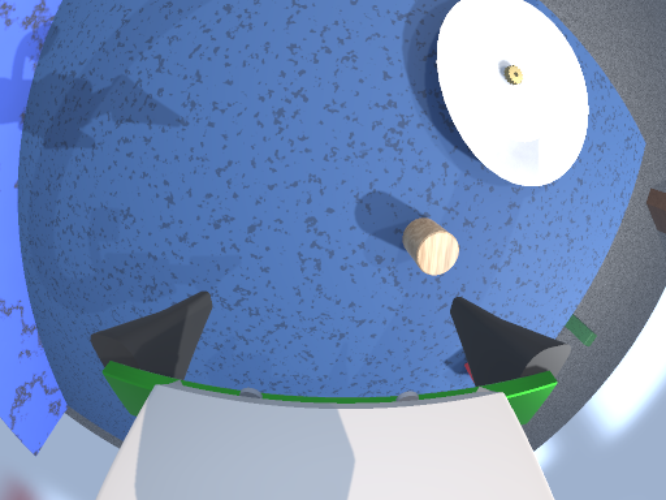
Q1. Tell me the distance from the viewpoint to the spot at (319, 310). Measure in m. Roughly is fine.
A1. 0.3

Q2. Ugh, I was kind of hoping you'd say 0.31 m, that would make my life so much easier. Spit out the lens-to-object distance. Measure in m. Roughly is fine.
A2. 0.3

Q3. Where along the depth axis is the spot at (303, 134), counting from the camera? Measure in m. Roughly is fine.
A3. 0.23

